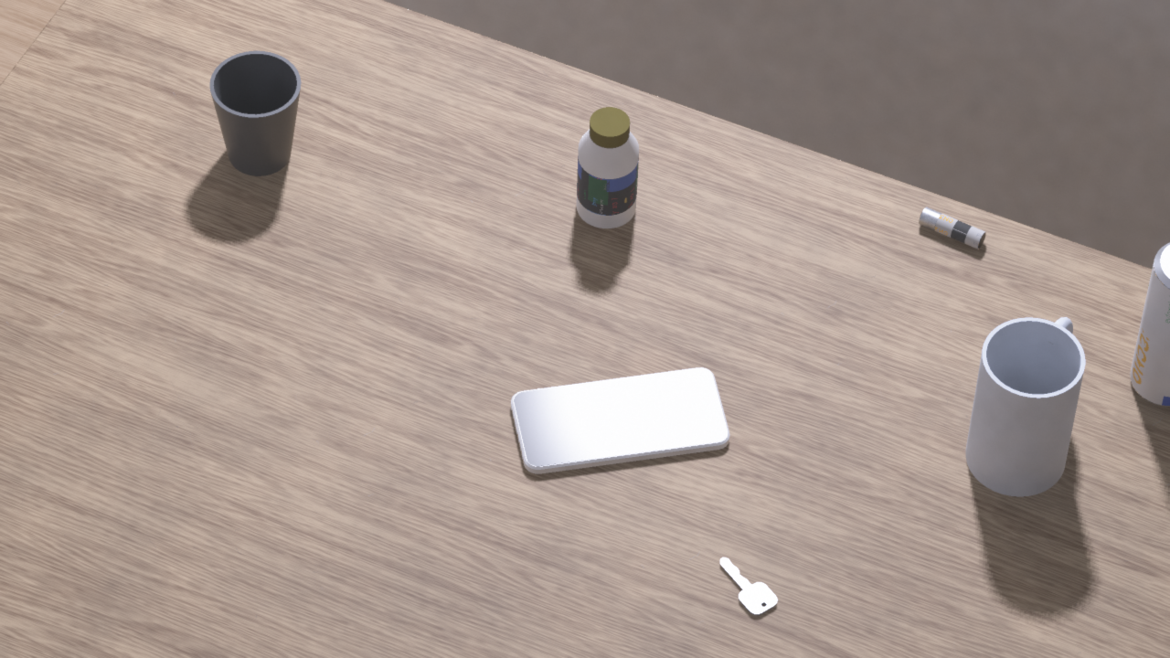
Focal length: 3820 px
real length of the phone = 0.15 m
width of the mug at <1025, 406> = 0.07 m
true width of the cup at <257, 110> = 0.06 m
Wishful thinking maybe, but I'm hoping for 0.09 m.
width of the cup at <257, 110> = 0.06 m
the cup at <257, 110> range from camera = 2.93 m
